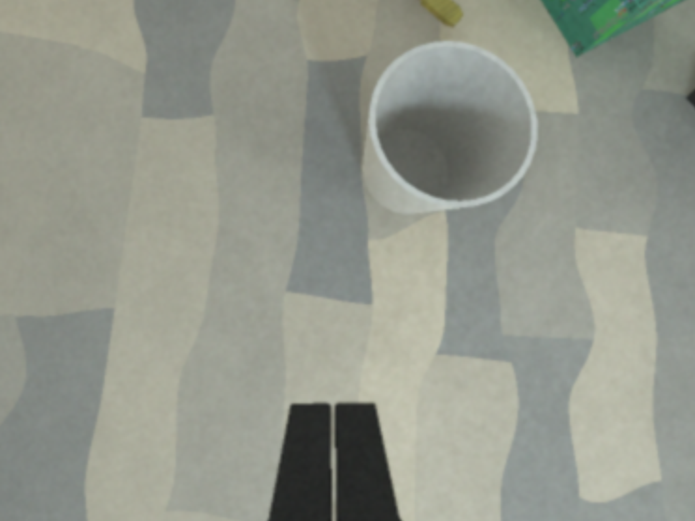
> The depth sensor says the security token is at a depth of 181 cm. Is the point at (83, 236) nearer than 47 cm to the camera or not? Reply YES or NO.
YES.
